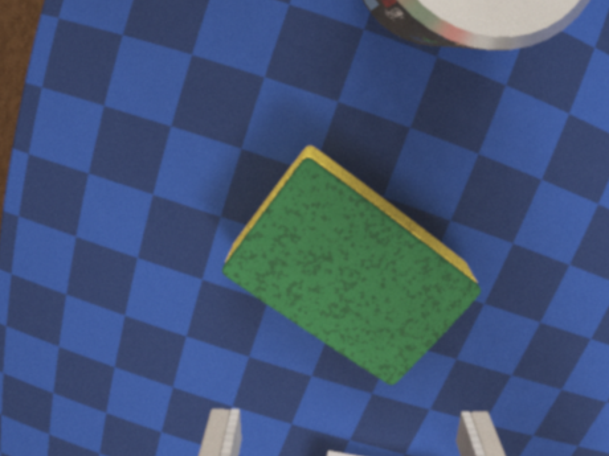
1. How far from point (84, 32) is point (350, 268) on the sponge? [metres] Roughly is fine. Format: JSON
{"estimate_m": 0.18}
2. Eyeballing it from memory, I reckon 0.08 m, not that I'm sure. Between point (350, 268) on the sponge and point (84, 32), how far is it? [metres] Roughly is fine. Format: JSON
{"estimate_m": 0.18}
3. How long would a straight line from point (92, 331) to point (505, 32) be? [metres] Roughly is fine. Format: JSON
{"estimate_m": 0.27}
